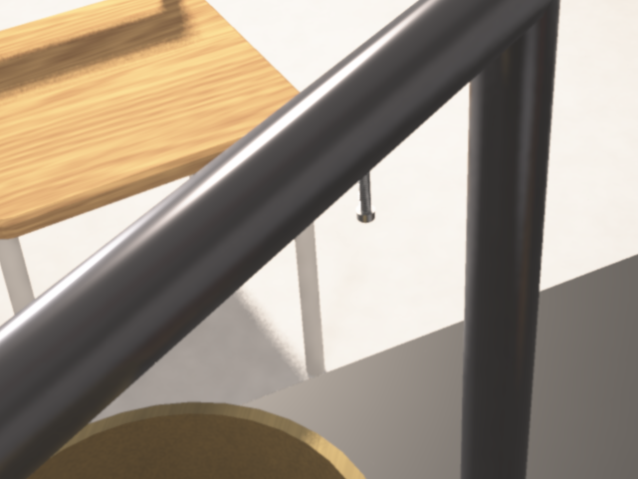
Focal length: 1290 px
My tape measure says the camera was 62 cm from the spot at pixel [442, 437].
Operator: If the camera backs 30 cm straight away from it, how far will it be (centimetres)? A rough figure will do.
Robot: 92 cm
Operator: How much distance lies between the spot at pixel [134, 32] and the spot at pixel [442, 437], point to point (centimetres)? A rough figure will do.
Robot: About 127 cm
